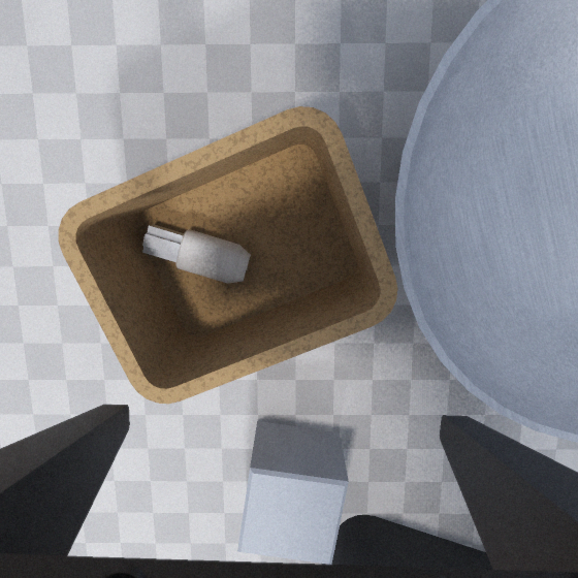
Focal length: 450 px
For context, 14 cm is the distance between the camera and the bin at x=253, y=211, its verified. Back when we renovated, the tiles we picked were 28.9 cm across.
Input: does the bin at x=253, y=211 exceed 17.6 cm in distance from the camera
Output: No.
